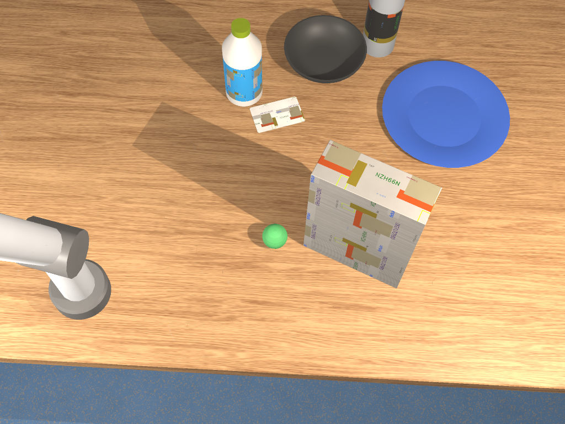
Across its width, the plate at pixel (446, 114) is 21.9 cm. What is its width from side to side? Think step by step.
True size ≈ 21.9 cm, as given
No estimate is needed, so the answer is 21.9 cm.
